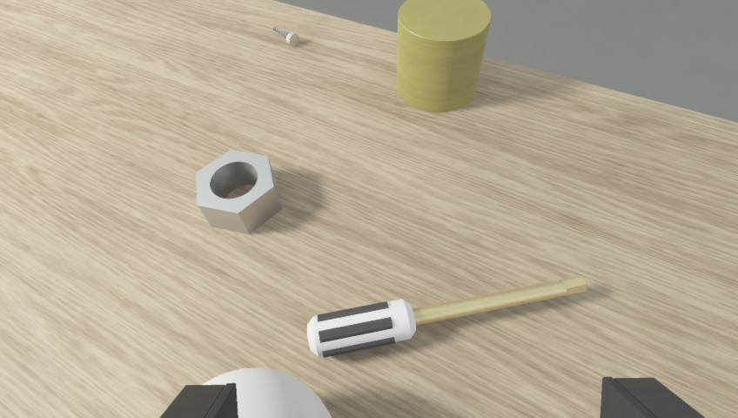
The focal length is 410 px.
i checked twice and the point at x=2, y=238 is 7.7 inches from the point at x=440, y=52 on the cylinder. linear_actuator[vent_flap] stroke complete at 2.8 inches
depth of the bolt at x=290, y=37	9 inches
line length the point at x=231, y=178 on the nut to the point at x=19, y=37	7.9 inches
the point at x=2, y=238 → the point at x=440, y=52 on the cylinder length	7.7 inches
